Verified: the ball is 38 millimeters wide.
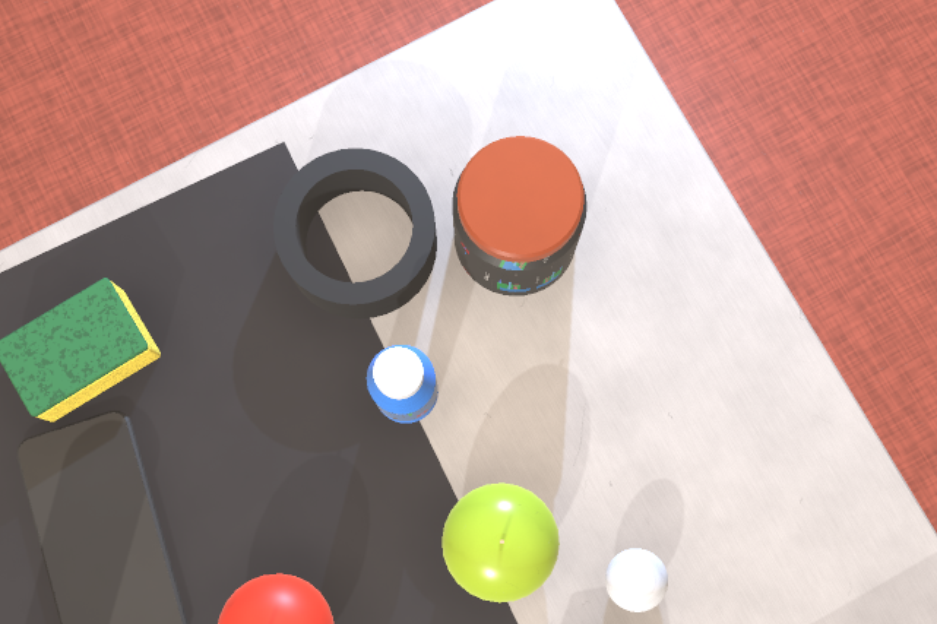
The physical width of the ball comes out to 38 millimeters.
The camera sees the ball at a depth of 738 millimeters.
